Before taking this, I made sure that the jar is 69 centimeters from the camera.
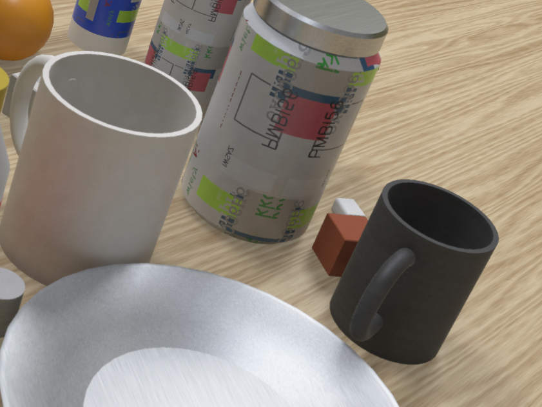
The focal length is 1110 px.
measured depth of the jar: 69 centimeters.
